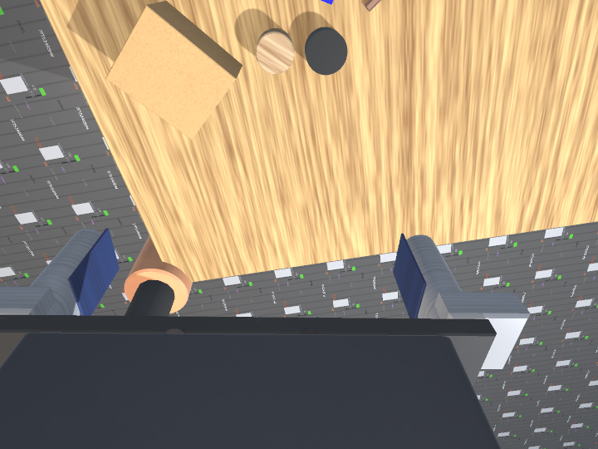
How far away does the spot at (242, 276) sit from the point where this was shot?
Looks like 169.7 cm.
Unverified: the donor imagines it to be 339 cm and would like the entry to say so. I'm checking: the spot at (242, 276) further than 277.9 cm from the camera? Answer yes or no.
no
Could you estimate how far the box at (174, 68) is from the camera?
Looks like 33.9 cm.
